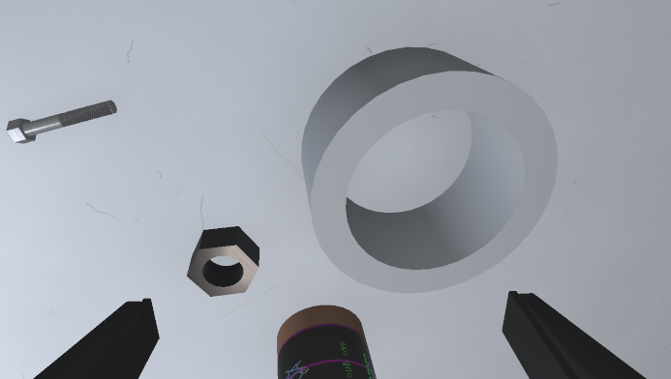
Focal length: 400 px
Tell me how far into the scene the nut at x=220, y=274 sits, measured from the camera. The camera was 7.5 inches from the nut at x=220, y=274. 7.5 inches
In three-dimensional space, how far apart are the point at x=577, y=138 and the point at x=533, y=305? 5.4 inches
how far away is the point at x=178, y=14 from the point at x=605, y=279 10.6 inches
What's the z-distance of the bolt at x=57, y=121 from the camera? 5.7 inches
